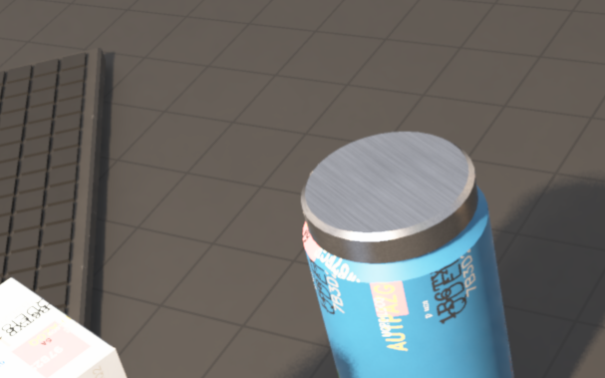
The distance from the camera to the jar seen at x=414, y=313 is 53.1 cm.
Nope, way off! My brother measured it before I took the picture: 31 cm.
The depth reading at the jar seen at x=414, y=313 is 31 cm.
